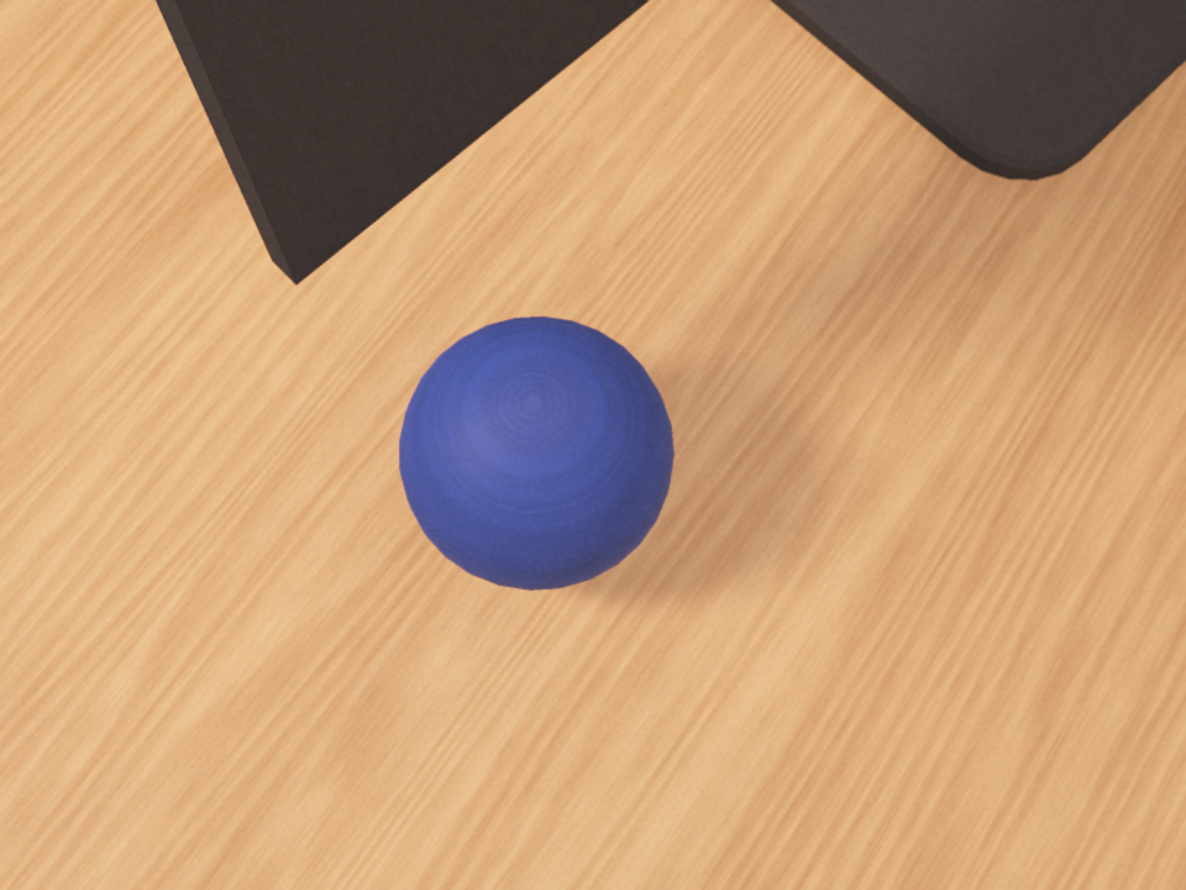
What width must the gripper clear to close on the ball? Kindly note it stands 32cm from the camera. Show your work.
Depth = 32.0 cm (your figure)
Edge pixels: (399, 453), (673, 453)
Span in pixels = 673 - 399 = 274 px
Focal length ≈ 1350 px
Physical span = depth * span in pixels / focal length = 32.0 * 274 / 1350 = 6.5 cm
